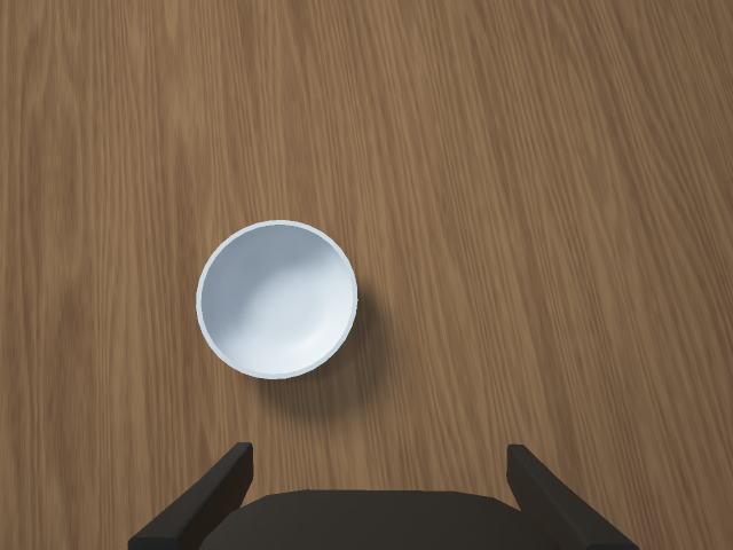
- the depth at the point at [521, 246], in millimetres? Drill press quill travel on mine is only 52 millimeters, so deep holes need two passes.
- 290 millimeters
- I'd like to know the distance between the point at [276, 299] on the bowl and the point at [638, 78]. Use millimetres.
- 322 millimeters
